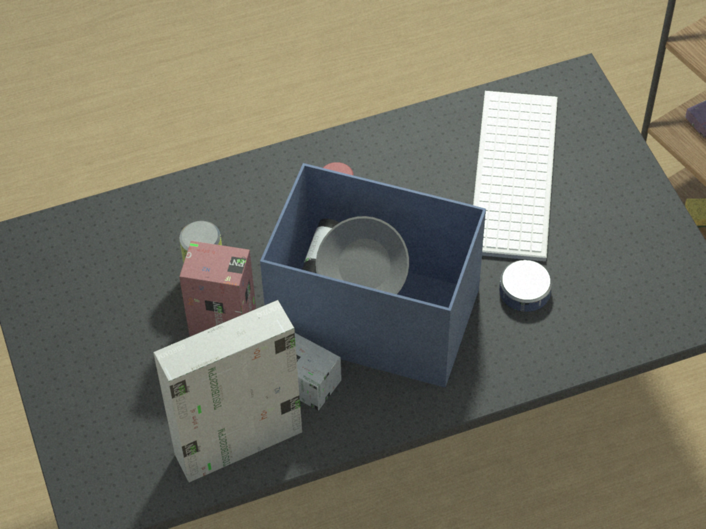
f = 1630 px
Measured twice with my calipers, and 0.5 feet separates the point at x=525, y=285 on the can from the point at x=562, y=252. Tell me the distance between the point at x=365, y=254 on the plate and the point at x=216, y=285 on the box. Roughly 1 foot
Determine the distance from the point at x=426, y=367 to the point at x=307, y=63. Roughly 6.8 feet
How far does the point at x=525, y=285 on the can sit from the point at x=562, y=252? 0.5 feet
